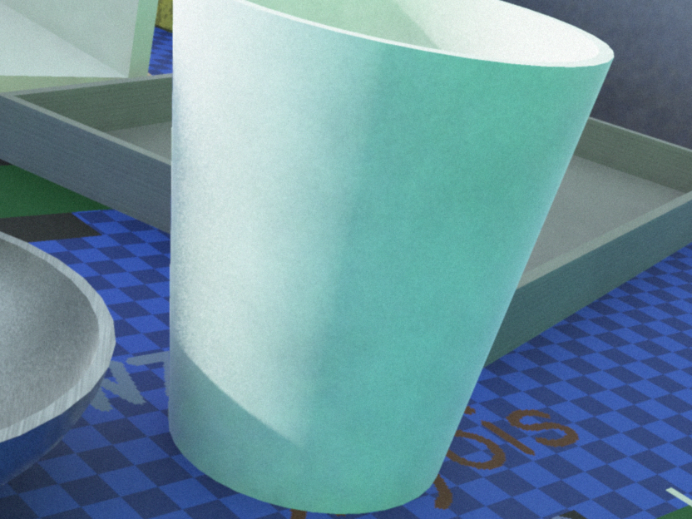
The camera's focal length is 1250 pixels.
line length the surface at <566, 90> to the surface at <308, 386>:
7.4 centimeters
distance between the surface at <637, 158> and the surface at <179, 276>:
34.5 centimeters
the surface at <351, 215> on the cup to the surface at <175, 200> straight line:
4.5 centimeters
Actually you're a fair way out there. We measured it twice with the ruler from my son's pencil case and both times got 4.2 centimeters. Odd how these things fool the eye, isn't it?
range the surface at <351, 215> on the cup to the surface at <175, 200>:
4.2 centimeters
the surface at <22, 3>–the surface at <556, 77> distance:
39 centimeters
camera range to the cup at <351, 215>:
20.9 centimeters
